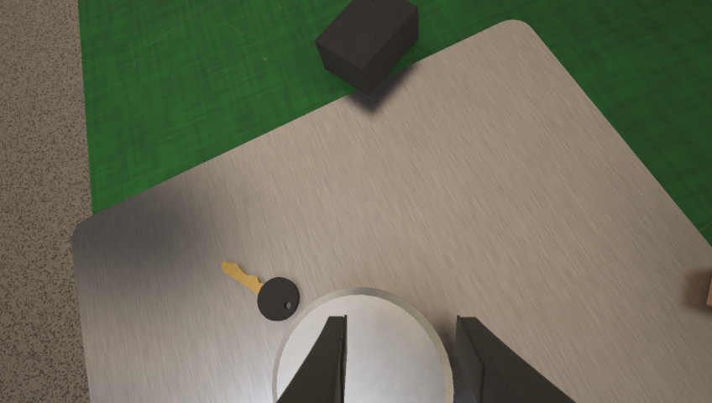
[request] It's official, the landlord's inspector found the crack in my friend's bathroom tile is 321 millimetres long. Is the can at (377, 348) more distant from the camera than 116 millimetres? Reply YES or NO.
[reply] YES
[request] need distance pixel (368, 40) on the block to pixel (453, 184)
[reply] 106 millimetres
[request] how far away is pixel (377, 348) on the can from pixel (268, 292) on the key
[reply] 81 millimetres
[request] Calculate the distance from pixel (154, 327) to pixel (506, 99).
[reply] 266 millimetres
